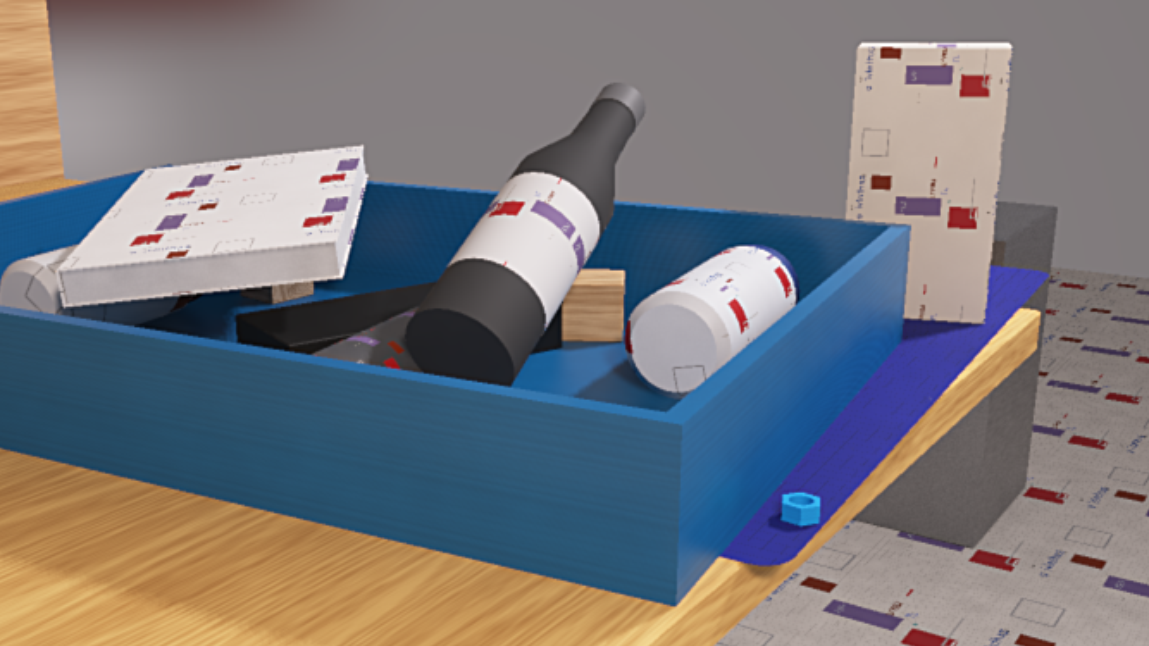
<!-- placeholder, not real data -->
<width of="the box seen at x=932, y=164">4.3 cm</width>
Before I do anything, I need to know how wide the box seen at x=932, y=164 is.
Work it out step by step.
Depth ~ 86.3 cm
Edges: (850, 174), (998, 184)
Span in the image = sqrt((998 - 850)**2 + (184 - 174)**2) = 148 px
Focal length ~ 1330 px
Physical span = depth * span in the image / focal length = 86.3 * 148 / 1330 = 9.6 cm
